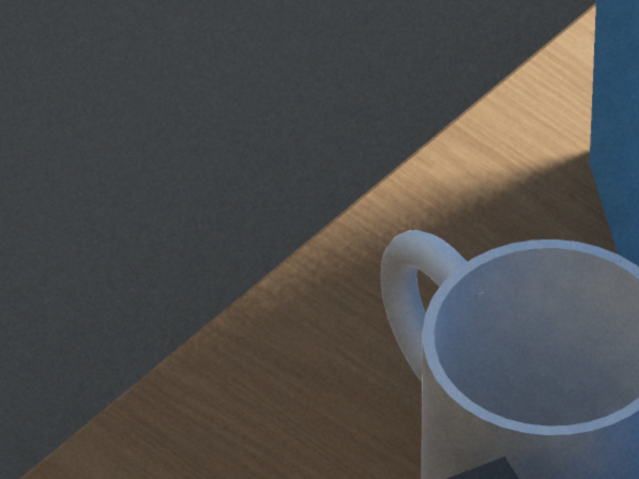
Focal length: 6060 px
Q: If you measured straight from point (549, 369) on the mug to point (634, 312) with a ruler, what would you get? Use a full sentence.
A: Between point (549, 369) on the mug and point (634, 312), the distance is 4 centimeters.
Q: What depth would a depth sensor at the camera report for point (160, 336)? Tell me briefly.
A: Point (160, 336) is at a depth of 249 centimeters.
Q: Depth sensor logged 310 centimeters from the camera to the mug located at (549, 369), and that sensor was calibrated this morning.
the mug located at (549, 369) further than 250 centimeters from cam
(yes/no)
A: yes
